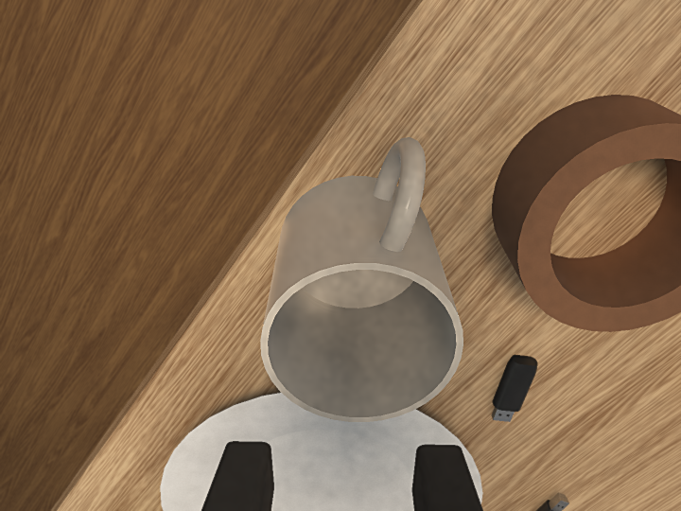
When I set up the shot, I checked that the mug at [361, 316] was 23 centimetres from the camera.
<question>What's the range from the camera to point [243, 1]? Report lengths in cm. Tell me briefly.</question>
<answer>The depth is 70 centimetres.</answer>
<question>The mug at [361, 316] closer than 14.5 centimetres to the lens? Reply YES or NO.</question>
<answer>NO</answer>
